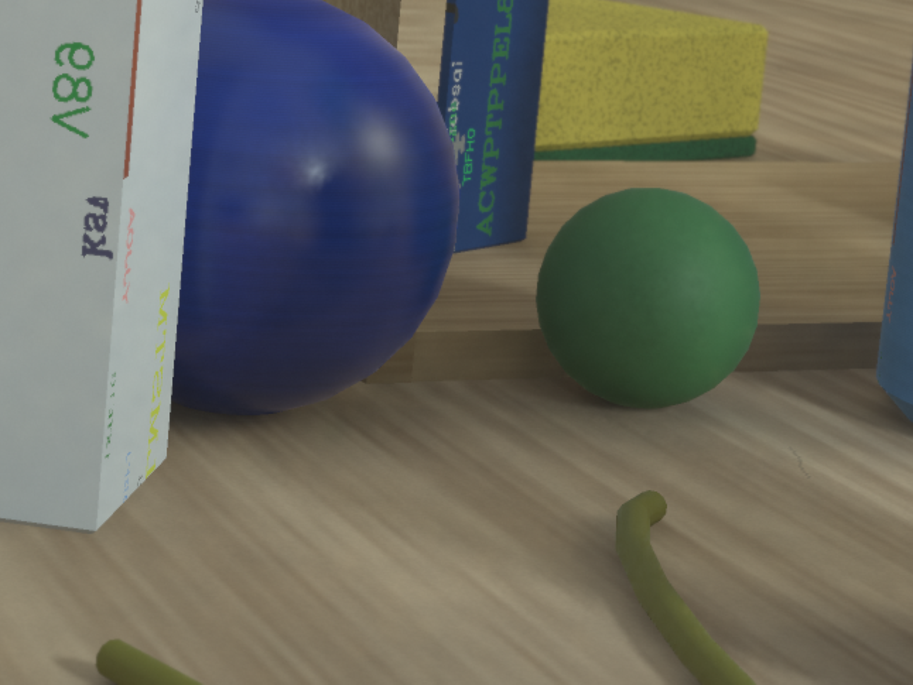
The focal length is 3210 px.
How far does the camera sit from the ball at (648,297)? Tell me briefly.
Along the camera's viewing axis, the ball at (648,297) is 56 cm out.
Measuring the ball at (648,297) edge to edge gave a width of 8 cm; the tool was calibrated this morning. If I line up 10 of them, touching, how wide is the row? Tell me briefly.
It works out to 80 cm.
